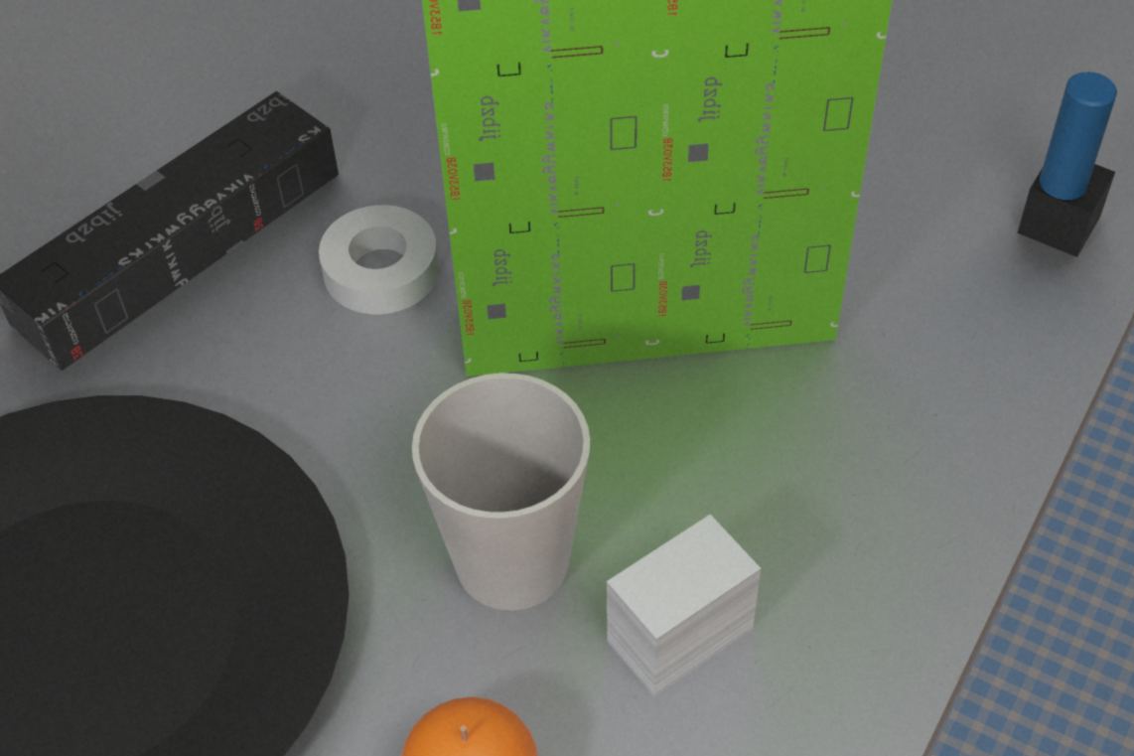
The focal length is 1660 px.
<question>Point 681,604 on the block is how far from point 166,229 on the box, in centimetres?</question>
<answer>36.5 centimetres.</answer>
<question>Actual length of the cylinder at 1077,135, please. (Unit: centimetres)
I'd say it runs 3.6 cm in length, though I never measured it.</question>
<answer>7.4 centimetres.</answer>
